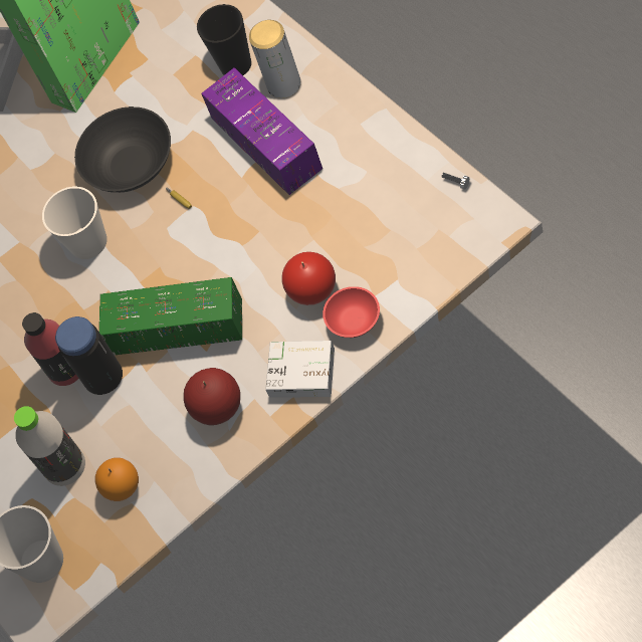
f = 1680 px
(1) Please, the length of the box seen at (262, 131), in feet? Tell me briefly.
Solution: The true length of the box seen at (262, 131), not its pixel size, is 0.7 ft.
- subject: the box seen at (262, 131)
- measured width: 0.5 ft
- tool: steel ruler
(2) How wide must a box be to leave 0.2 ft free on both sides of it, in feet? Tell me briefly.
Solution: That comes to 0.9 ft.
